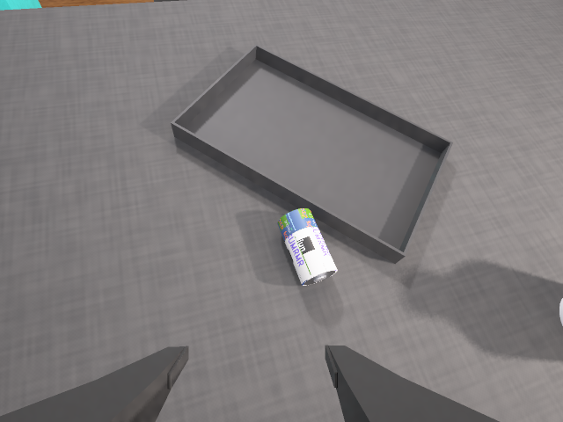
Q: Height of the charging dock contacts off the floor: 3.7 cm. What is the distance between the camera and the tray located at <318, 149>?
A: 36.4 cm.
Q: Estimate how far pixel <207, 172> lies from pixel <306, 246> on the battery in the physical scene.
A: 13.4 cm.
